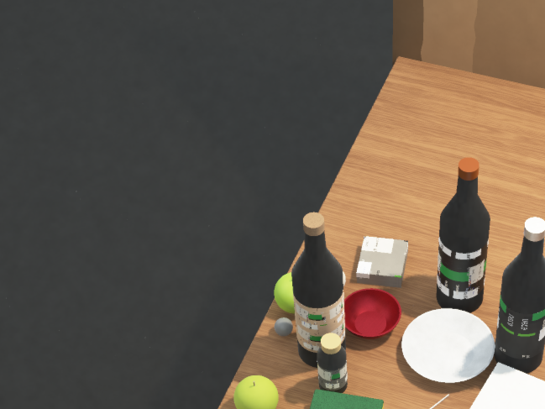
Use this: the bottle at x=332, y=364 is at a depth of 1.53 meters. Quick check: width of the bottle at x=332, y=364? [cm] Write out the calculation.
Depth = 153.0 cm (given)
Edge pixels: (318, 363), (346, 362)
Apparent span = sqrt((346 - 318)^2 + (363 - 362)^2) = 28 px
Focal length ≈ 1340 px
Real span = depth * apparent span / focal length = 153.0 * 28 / 1340 = 3.2 cm
